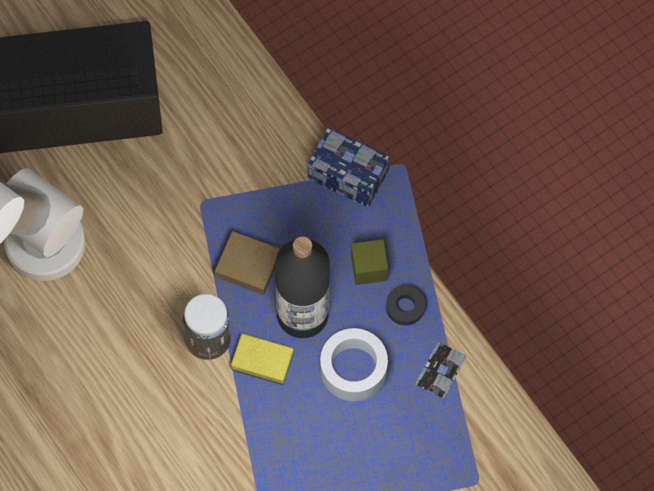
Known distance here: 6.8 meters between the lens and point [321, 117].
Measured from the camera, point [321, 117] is 6.8 meters away.
